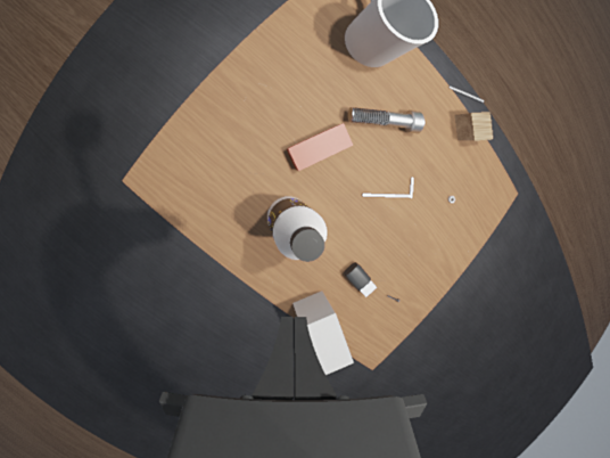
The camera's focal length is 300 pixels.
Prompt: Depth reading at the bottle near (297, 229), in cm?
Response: about 27.4 cm

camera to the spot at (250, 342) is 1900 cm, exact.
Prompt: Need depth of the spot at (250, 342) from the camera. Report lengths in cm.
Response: That 1900 cm doesn't fit this picture. I'd estimate 42.1 cm.

